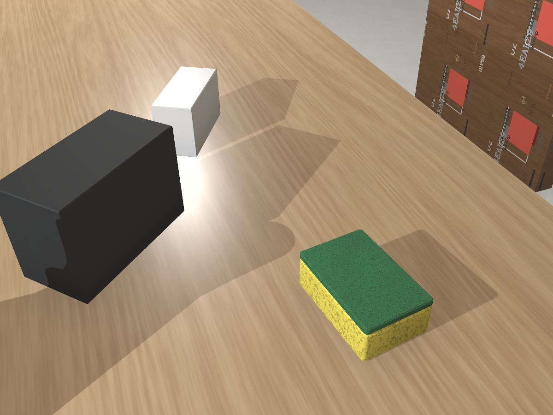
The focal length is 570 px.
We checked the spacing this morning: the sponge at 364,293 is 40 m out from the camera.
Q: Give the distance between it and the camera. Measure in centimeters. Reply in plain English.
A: About 39.9 cm, going by the photo. Is 40 m a typo?
